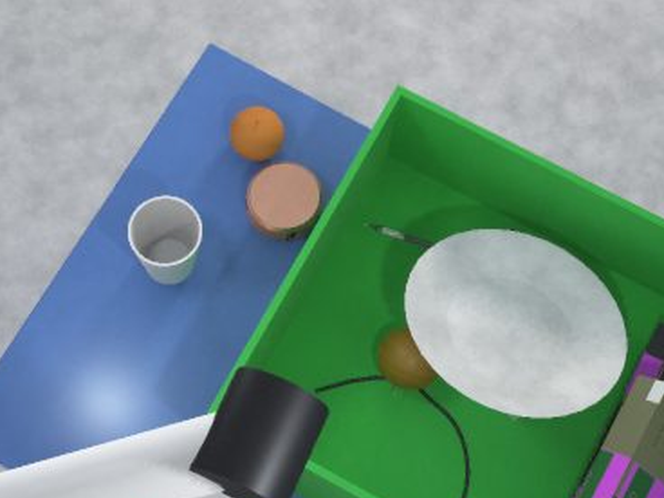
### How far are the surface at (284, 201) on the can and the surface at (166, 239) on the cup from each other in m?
About 0.14 m.

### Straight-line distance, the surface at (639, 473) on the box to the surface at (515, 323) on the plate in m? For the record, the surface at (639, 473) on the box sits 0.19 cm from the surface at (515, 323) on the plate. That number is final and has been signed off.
About 0.19 m, going by the photo. Is 0.19 cm a typo?

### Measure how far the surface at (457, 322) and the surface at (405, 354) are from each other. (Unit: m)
About 0.08 m.

